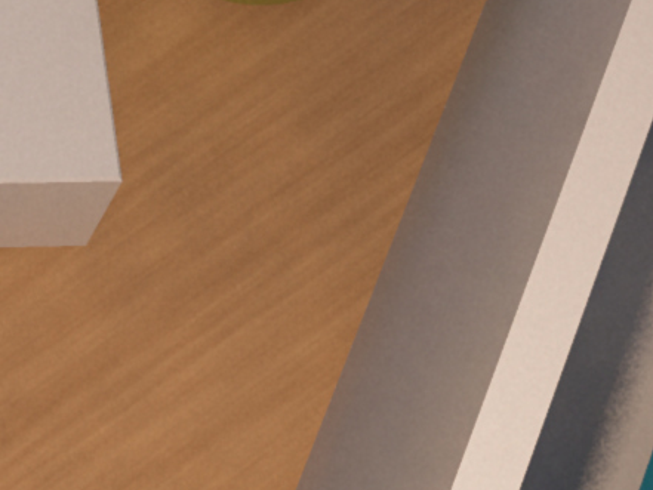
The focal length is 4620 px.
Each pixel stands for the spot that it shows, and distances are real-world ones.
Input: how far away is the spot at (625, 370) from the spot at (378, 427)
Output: 143 mm
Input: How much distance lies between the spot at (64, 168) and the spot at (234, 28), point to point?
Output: 87 mm
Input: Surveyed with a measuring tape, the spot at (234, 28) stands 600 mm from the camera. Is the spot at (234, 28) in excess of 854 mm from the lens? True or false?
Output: False
